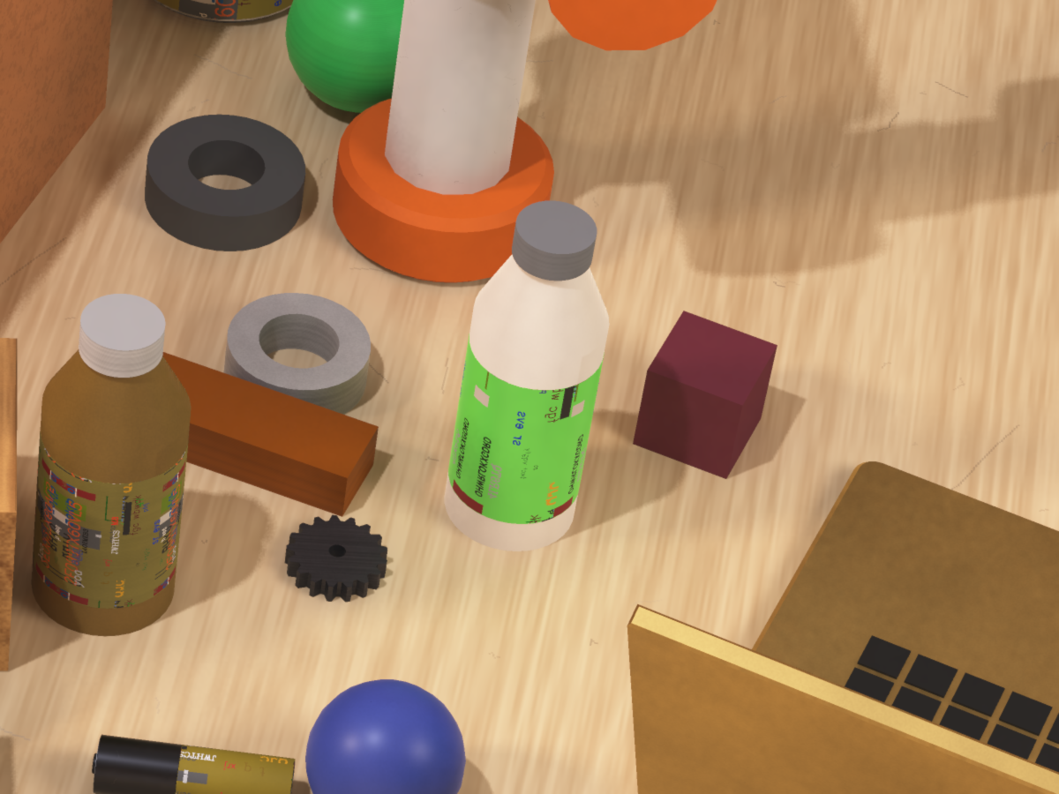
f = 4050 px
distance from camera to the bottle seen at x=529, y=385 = 1.5 metres
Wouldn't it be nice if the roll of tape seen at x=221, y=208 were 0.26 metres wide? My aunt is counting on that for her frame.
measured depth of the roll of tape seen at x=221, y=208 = 1.66 metres
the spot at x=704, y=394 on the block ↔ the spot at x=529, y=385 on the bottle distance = 0.11 metres
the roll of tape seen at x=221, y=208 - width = 0.06 metres
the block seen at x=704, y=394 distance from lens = 1.58 metres
